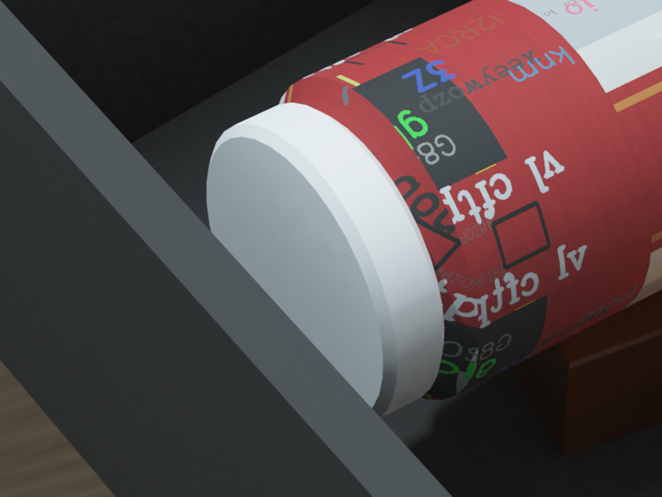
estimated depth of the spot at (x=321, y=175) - 0.71 m
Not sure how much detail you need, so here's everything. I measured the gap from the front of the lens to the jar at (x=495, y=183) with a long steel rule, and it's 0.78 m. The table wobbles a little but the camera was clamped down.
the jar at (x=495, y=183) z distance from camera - 0.78 m
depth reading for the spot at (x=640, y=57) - 0.8 m
